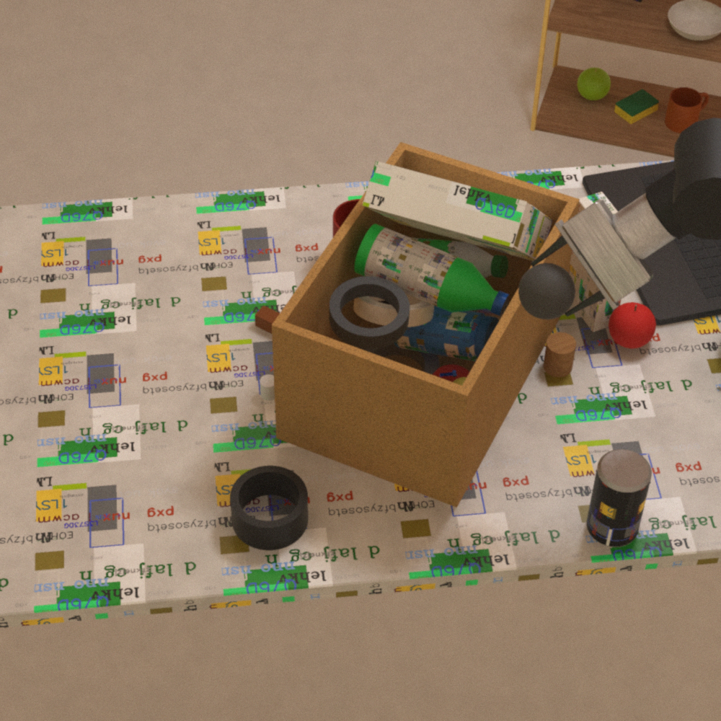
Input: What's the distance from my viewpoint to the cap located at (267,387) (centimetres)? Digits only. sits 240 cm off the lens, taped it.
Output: 240
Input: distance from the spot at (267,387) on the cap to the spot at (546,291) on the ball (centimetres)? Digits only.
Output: 51
